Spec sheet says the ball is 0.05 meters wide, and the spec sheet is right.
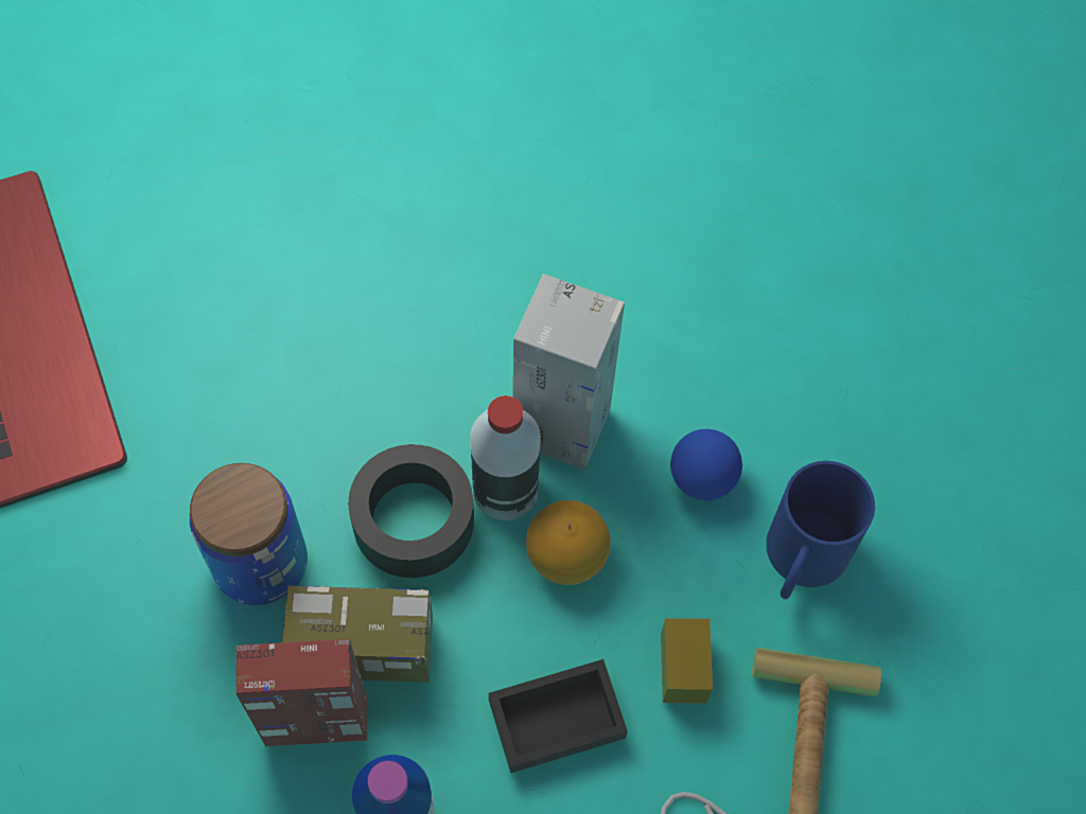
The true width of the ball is 0.05 meters.
